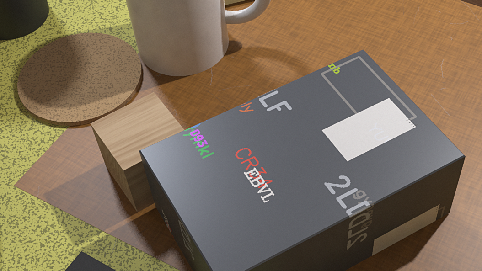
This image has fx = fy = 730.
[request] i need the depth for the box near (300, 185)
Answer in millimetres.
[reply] around 401 millimetres
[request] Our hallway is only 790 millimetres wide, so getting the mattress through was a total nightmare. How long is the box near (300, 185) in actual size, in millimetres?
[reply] around 165 millimetres
